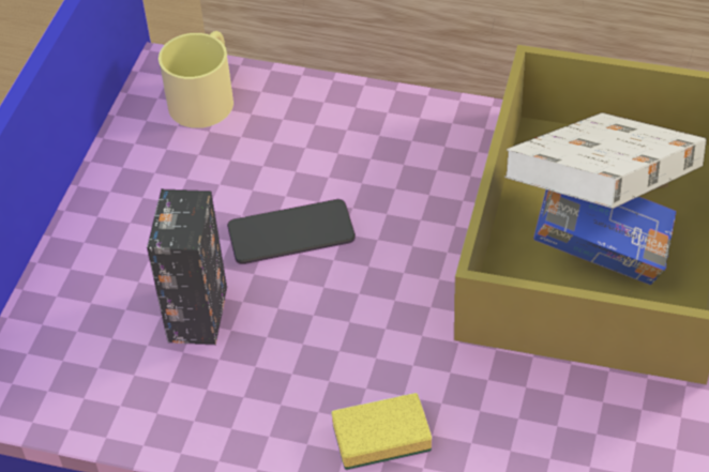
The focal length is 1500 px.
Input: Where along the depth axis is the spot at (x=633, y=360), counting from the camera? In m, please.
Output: About 1.72 meters.
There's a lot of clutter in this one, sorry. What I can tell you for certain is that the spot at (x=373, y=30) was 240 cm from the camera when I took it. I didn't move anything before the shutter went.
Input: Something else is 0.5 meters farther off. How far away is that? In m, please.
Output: 2.9 meters.
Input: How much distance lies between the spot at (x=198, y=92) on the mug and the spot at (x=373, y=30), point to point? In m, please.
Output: About 0.46 meters.
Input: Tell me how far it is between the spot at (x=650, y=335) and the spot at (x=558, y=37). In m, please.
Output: About 0.73 meters.
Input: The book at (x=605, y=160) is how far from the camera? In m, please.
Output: About 1.74 meters.
